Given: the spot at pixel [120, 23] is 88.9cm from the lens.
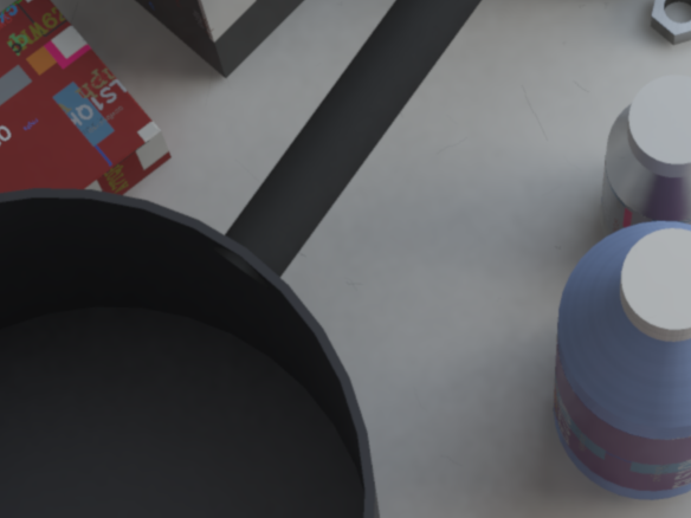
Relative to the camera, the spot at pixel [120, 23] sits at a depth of 88.9cm.
